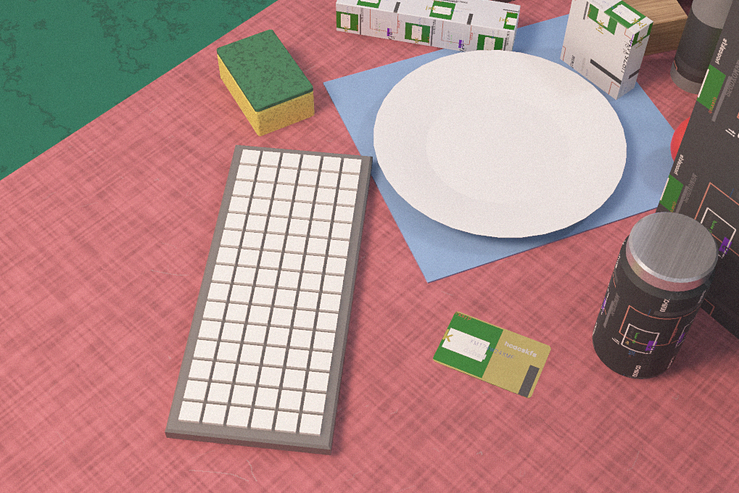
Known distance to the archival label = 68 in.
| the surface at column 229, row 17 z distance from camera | 98.6 in. |
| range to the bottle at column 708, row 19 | 38.8 in. |
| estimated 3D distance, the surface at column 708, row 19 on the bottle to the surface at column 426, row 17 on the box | 10.6 in. |
